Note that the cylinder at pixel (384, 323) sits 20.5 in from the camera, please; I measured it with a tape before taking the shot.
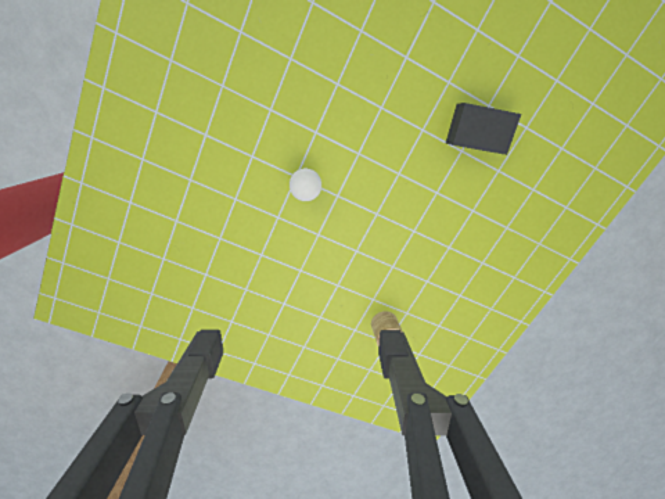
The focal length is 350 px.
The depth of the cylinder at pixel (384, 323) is 20.5 in.
